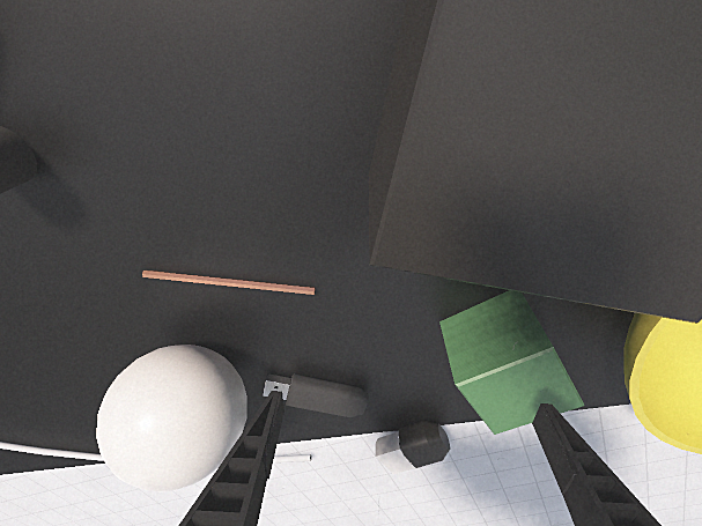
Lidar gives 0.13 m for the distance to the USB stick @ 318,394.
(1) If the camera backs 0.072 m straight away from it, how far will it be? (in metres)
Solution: 0.202 m
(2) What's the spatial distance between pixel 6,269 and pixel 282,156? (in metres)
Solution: 0.095 m
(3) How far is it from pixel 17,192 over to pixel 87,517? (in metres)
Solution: 0.197 m
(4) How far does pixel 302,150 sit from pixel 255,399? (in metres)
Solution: 0.098 m
